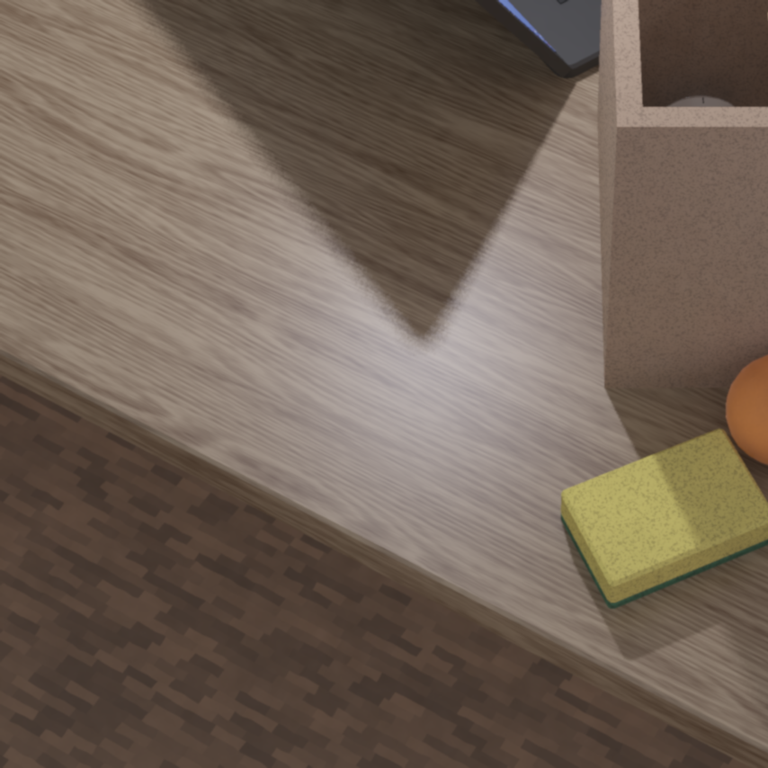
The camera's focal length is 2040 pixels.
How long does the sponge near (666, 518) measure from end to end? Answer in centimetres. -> approx. 10 centimeters
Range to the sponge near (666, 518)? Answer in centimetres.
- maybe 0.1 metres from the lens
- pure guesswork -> approx. 105.7 centimeters
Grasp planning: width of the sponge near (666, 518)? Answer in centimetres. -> approx. 6.7 centimeters
